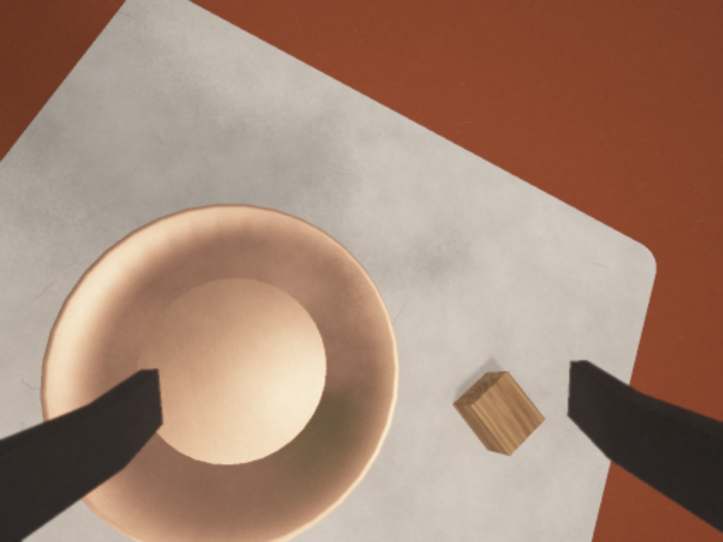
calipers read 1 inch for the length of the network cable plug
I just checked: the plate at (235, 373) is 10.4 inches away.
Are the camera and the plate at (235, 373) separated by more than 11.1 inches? No
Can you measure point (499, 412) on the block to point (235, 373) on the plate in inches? 5.8 inches
